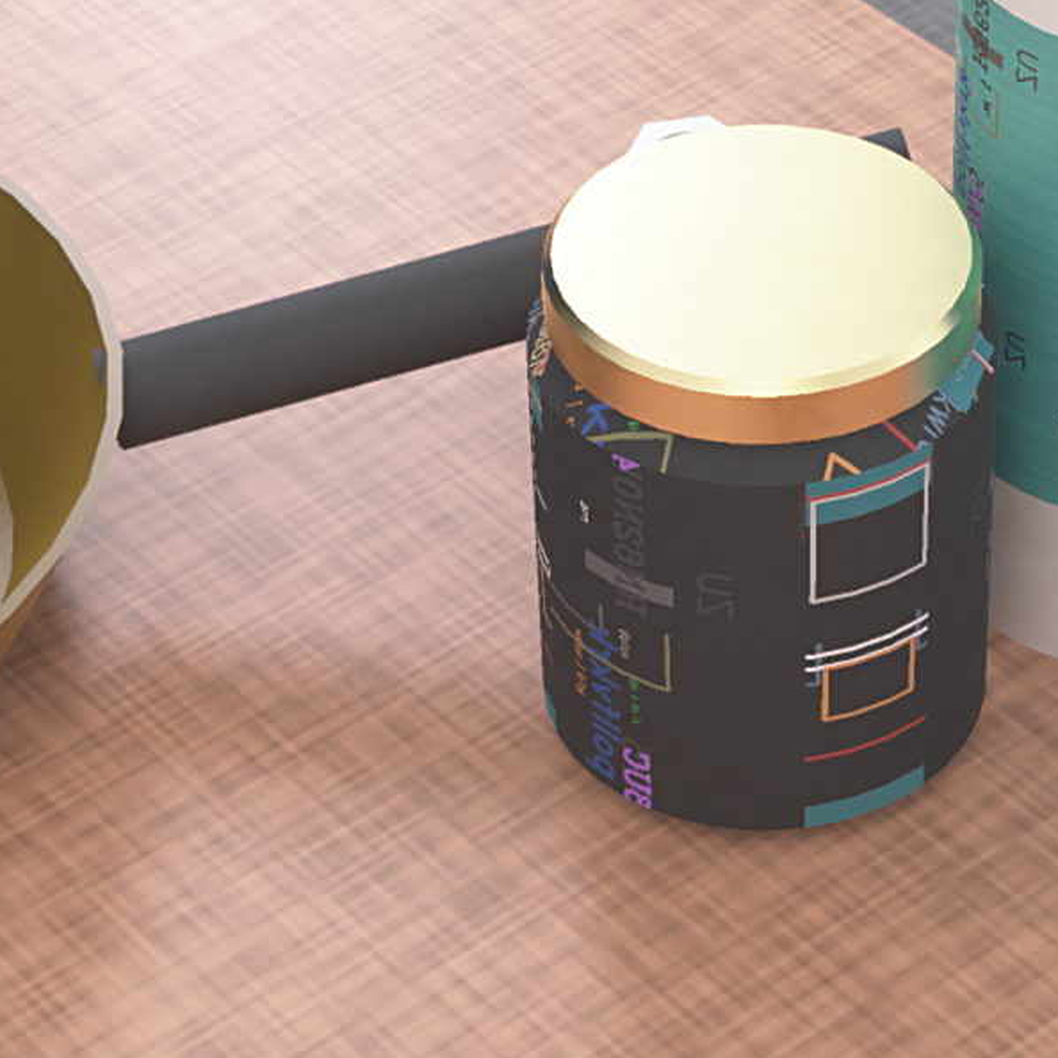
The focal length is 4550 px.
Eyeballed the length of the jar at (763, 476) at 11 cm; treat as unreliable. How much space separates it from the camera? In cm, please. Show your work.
True size ~ 13.5 cm
Edge pixels: (762, 125), (762, 829)
Size in the image = 829 - 125 = 704 px
Depth = focal length * true size / size in the image = 4550 * 13.5 / 704 = 87.3 cm
